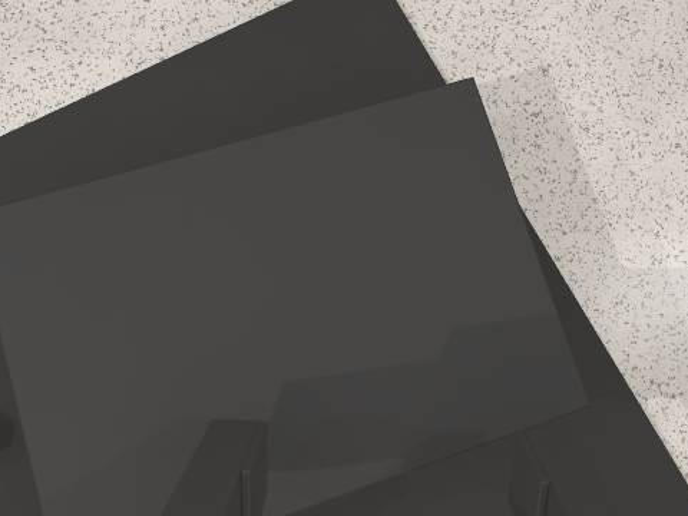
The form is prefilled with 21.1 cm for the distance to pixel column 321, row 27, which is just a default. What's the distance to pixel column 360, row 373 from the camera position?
Close to 16.7 cm.
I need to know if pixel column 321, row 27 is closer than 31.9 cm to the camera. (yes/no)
Yes.
